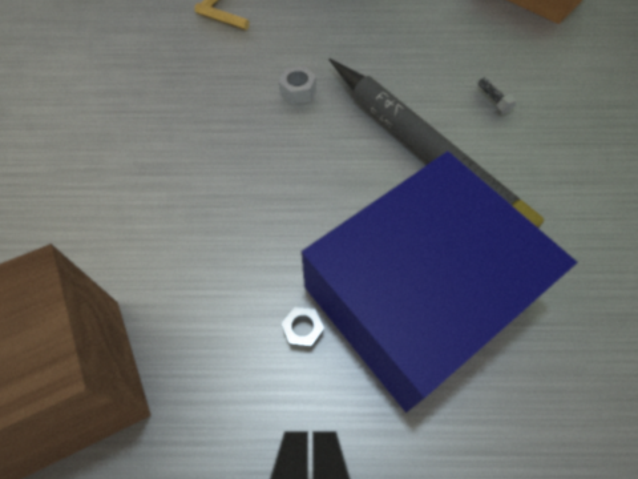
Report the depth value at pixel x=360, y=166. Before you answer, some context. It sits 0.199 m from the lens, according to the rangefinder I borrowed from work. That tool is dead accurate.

0.199 m

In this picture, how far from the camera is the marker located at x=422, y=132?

0.193 m

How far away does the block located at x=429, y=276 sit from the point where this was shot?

0.14 m

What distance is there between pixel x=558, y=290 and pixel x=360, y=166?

0.093 m

